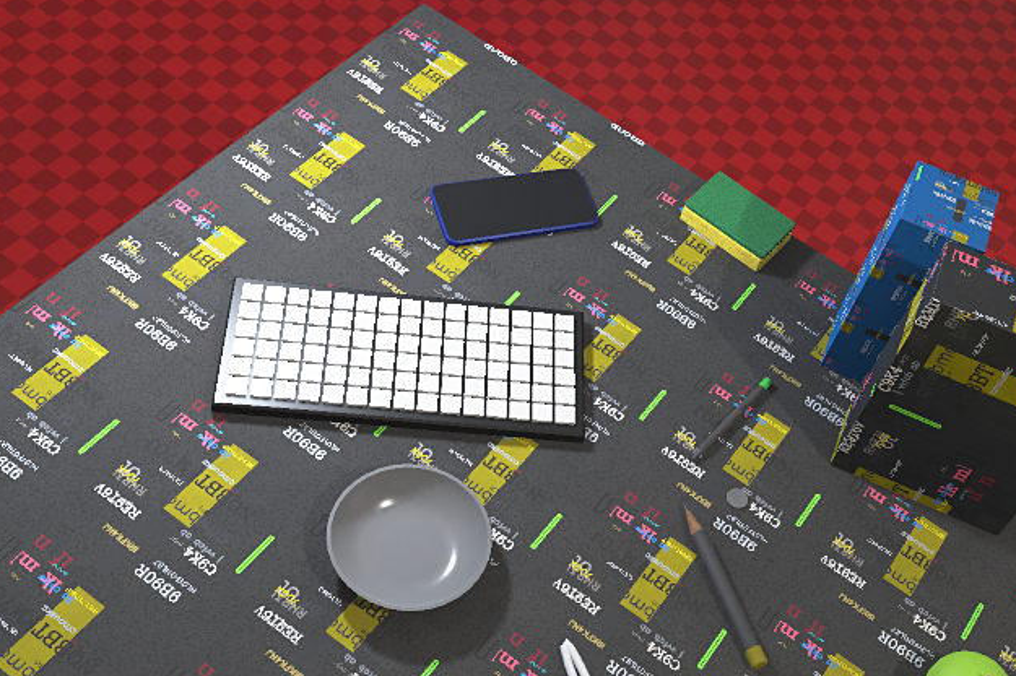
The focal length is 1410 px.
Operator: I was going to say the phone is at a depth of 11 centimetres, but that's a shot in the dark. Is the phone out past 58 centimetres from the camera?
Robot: yes
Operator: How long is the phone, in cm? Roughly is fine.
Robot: 15 centimetres
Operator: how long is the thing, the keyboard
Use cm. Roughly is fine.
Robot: 30 centimetres
